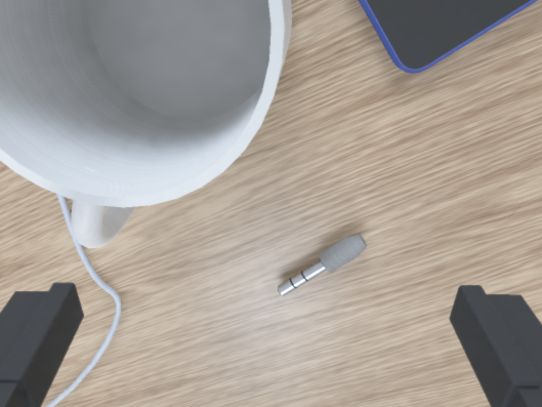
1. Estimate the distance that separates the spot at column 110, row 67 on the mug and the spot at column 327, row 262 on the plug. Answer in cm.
13.9cm
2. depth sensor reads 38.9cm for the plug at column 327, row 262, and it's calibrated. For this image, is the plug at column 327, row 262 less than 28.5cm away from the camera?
no
